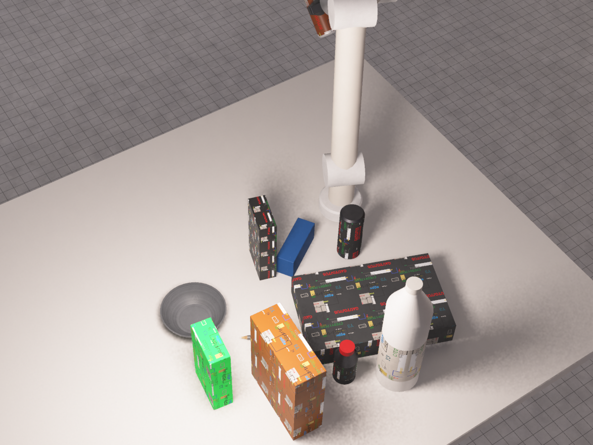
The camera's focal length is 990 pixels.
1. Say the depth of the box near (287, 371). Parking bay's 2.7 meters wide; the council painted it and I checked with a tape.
It's 1.76 meters away.
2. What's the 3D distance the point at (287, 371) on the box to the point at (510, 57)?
That's roughly 2.43 meters.
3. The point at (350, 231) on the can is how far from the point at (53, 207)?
0.69 meters or so.
